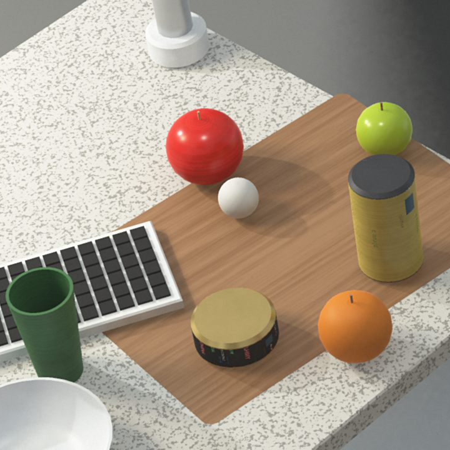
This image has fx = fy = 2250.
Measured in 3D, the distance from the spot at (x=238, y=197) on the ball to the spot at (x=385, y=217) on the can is 0.2 m.
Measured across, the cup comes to 0.06 m.
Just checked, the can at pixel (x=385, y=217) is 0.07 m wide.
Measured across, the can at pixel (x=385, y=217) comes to 0.07 m.
